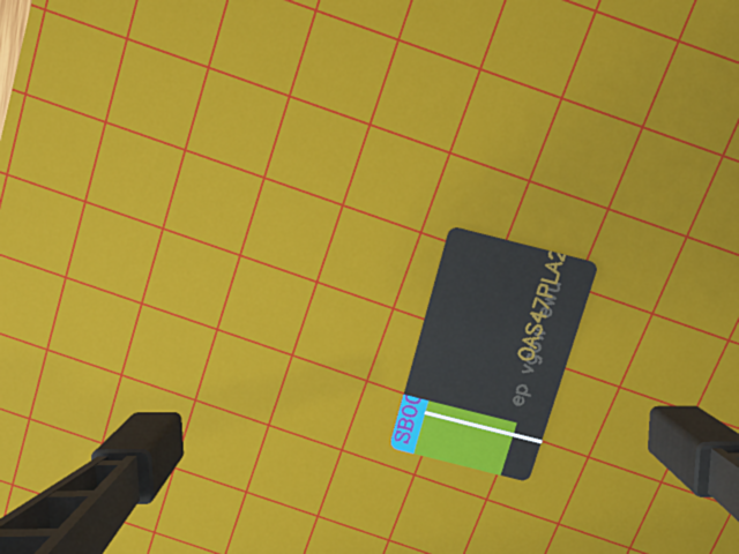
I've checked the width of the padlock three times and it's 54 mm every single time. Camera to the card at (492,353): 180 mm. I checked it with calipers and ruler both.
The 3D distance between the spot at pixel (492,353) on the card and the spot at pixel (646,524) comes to 75 mm.
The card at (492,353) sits 180 mm from the camera.
